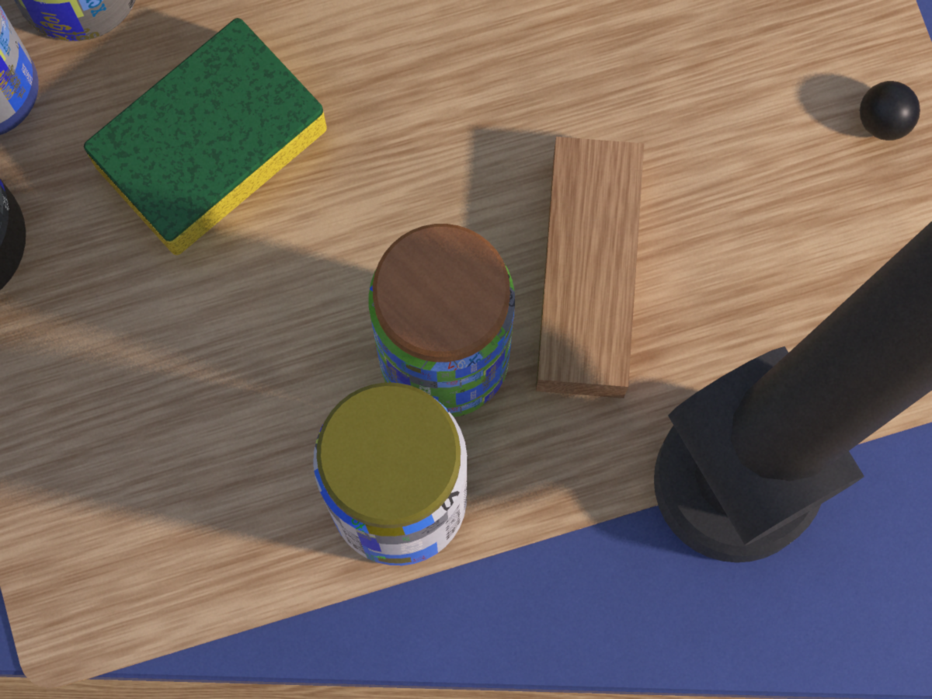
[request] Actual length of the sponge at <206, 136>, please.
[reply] Approx. 105 mm.
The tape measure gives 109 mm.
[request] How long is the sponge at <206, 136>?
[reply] 109 mm.
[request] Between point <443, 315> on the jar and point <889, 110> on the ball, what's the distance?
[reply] Approx. 291 mm.
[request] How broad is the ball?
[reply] Approx. 31 mm.
